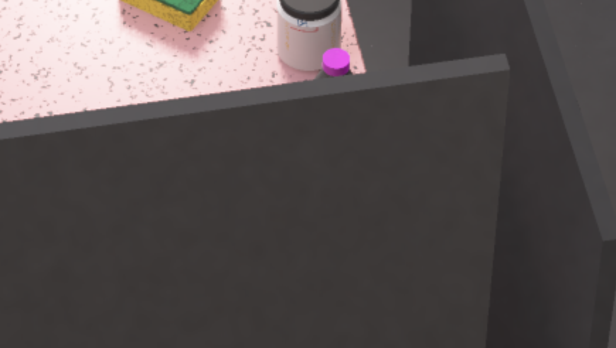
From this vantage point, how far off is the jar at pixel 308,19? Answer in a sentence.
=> It's 11.1 feet away.
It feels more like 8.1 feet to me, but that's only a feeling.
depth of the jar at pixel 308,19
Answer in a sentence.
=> It's about 11.1 feet away.
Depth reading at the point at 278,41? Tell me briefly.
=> About 11.3 feet.
